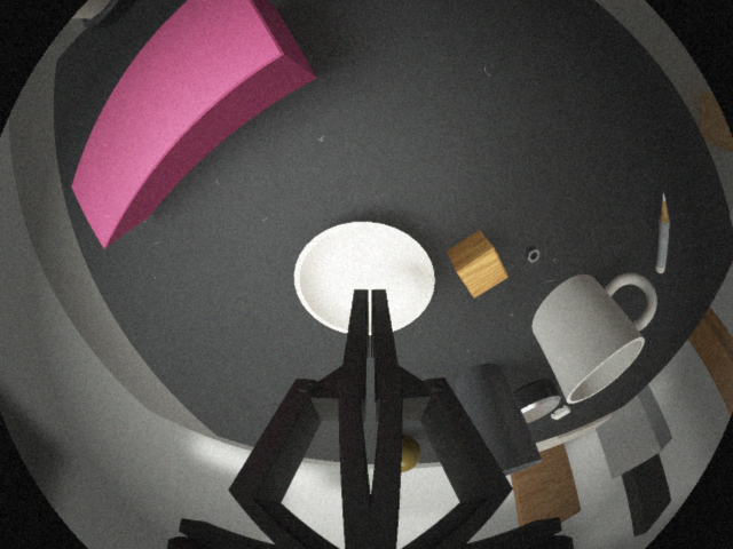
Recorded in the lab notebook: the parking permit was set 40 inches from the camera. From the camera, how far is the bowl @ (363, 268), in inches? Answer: around 5.9 inches
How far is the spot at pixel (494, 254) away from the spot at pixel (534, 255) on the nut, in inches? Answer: around 2.1 inches
